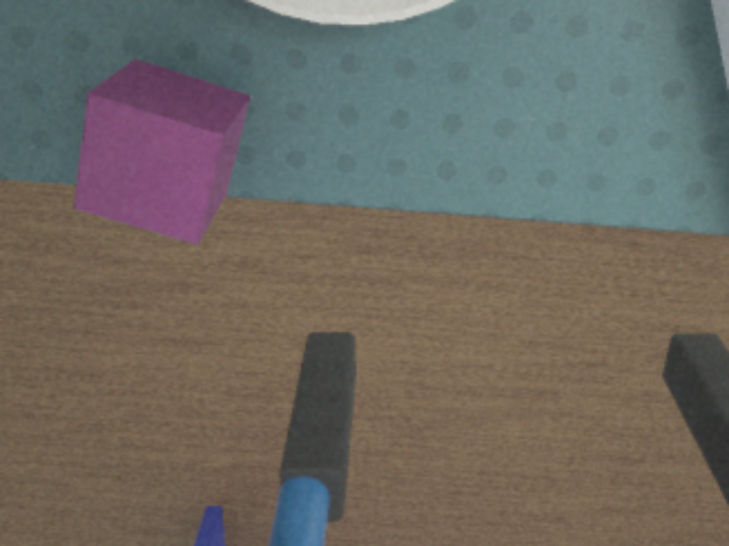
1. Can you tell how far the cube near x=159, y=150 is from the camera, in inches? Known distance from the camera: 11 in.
11 in
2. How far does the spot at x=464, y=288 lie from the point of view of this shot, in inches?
64.4 in
